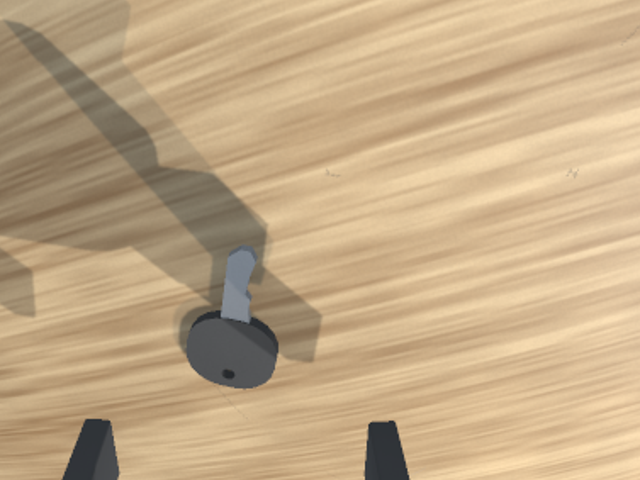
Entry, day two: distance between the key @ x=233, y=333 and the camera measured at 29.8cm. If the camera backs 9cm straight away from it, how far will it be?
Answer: Going by the figure you gave, it's 38.8cm.
